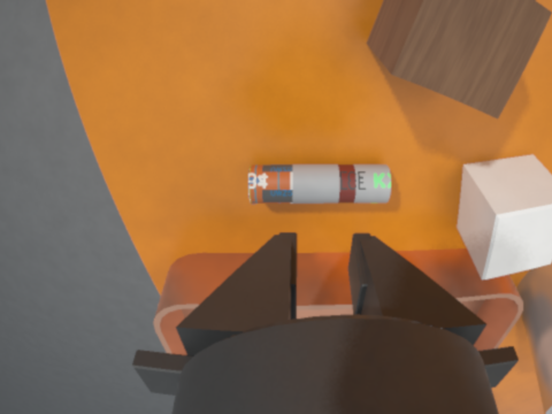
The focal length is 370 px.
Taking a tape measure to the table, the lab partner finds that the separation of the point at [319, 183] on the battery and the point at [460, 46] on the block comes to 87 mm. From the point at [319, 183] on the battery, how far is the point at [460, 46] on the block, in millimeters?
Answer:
87
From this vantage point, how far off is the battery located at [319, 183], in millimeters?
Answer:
166
